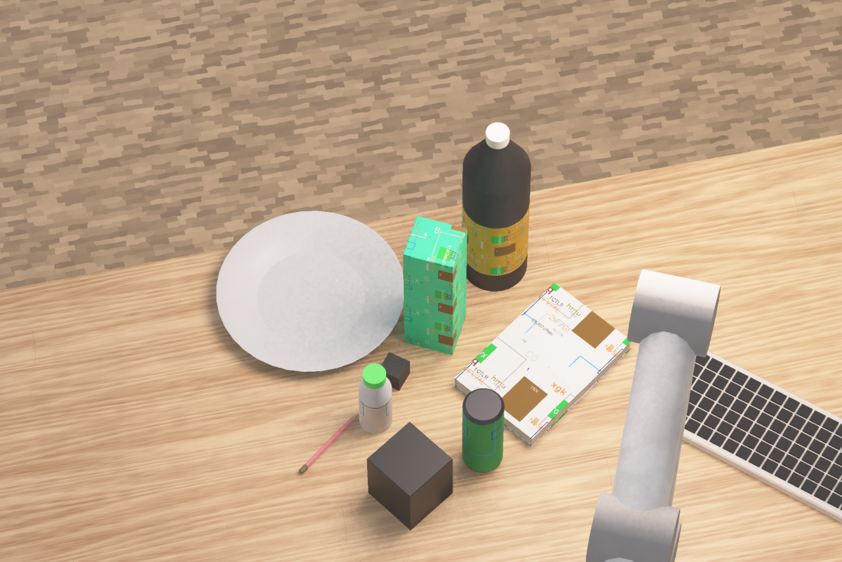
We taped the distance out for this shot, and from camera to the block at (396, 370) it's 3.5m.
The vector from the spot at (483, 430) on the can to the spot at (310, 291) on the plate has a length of 0.32m.
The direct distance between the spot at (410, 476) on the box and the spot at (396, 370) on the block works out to 0.17m.
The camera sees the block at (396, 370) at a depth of 3.5m.
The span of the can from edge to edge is 0.04m.
